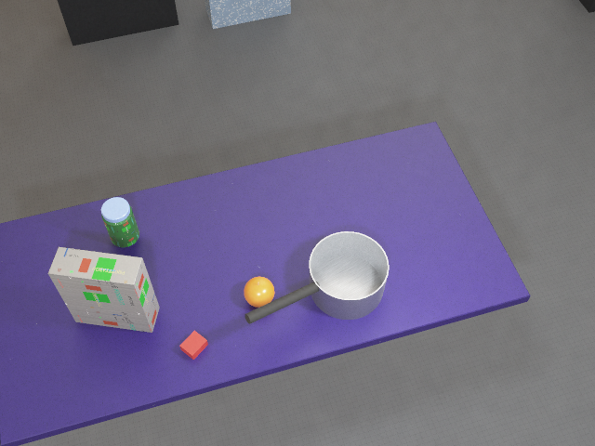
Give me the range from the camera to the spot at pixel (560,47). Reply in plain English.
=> Along the camera's viewing axis, the spot at pixel (560,47) is 3.32 m out.
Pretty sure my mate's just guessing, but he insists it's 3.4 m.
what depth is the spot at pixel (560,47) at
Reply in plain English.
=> Relative to the camera, the spot at pixel (560,47) sits at a depth of 3.32 m.
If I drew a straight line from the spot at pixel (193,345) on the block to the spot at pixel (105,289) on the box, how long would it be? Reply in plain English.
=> Taking depth into account, the spot at pixel (193,345) on the block and the spot at pixel (105,289) on the box are 0.23 m apart.
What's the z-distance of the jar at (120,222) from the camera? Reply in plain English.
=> Relative to the camera, the jar at (120,222) sits at a depth of 1.59 m.
